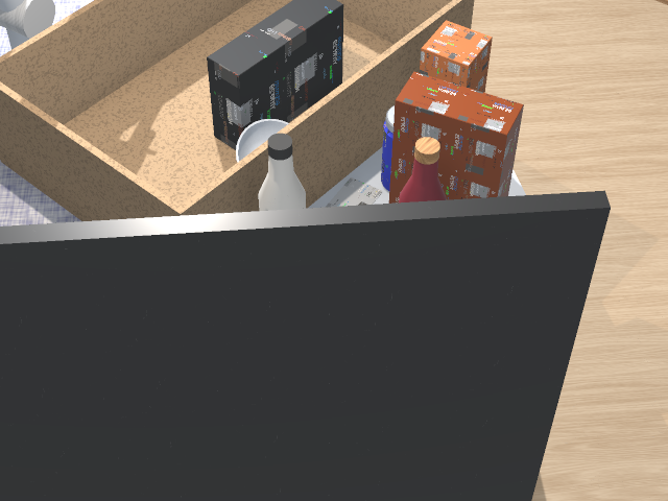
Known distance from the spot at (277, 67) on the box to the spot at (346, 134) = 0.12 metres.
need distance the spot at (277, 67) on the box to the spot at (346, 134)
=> 0.12 metres
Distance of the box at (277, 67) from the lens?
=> 1.38 metres
